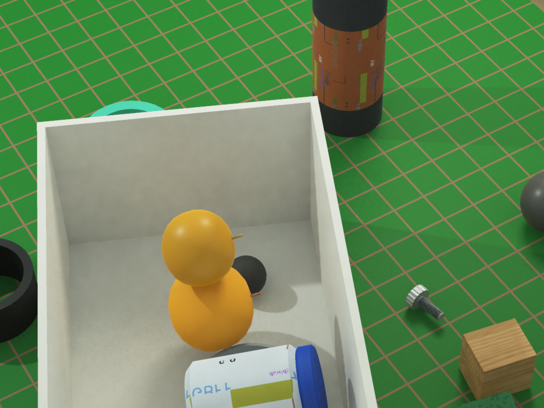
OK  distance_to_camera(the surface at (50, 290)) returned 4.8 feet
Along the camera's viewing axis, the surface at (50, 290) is 4.8 feet out.
